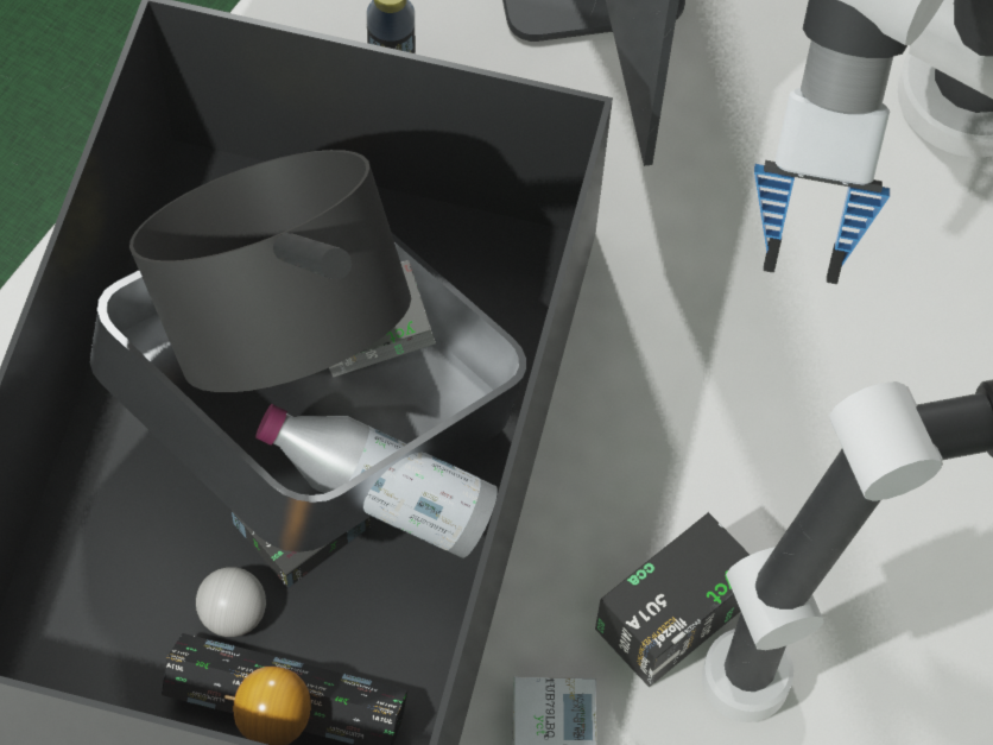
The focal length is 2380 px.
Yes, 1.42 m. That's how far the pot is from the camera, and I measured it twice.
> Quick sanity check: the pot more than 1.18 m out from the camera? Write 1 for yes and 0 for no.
1
